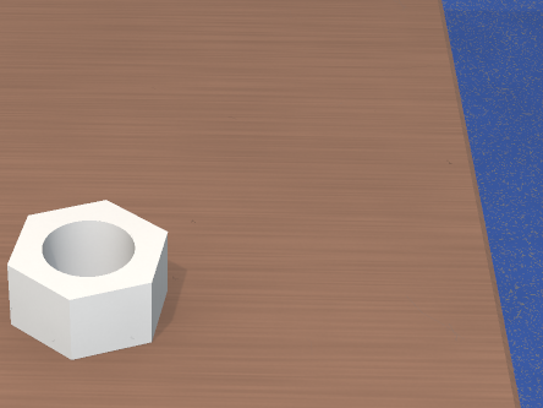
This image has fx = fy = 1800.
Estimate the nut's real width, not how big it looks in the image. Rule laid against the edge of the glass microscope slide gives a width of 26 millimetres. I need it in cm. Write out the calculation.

Distance ~ 47.5 cm
Endpoints: (9, 279), (166, 279)
Apparent span = 166 - 9 = 157 px
True span = distance * apparent span / focal length = 47.5 * 157 / 1800 = 4.1 cm
